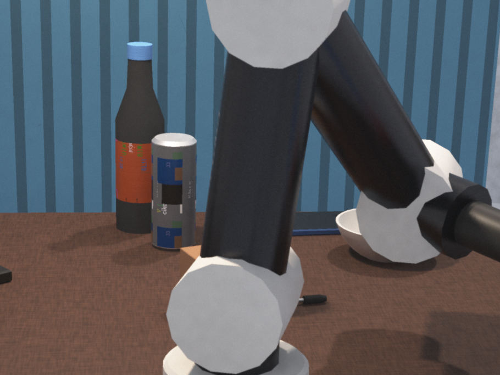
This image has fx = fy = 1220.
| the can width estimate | 5cm |
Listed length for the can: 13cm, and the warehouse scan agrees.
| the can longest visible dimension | 13cm |
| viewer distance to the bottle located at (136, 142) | 137cm |
